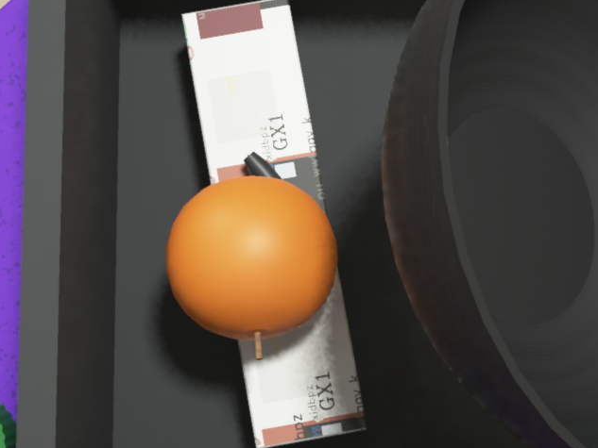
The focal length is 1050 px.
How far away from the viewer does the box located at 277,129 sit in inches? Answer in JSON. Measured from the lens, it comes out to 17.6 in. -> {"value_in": 17.6}
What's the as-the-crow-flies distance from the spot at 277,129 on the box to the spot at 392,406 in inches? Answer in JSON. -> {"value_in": 5.3}
